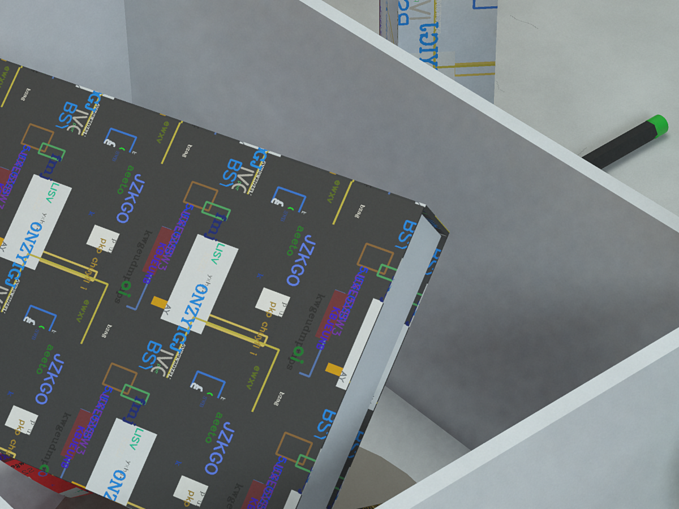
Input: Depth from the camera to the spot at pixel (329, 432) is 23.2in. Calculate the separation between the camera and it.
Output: It's 23.2in away.
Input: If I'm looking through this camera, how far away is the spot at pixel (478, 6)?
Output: It's 28.5in away.
